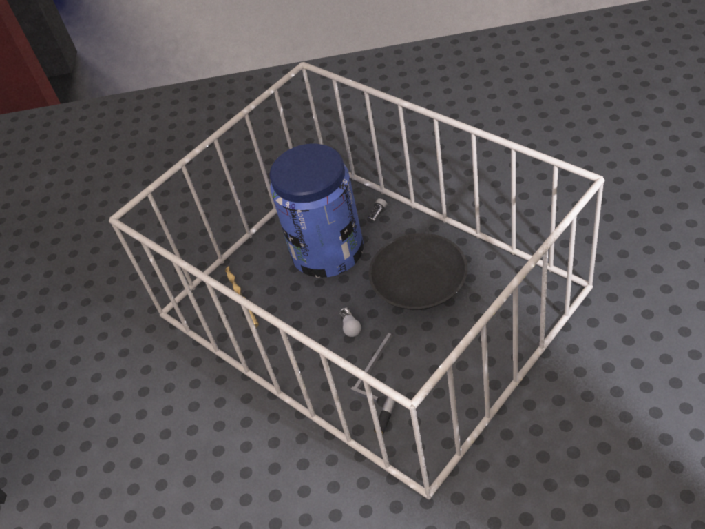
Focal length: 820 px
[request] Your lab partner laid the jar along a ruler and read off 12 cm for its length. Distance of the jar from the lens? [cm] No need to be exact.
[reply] 67
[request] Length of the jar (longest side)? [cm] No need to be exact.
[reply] 12
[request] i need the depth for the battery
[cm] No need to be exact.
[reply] 63
